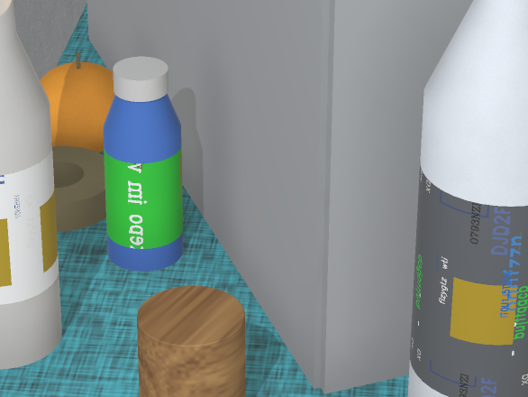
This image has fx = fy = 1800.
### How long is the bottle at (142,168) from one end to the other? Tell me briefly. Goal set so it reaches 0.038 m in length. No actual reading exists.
It's 0.123 m long.

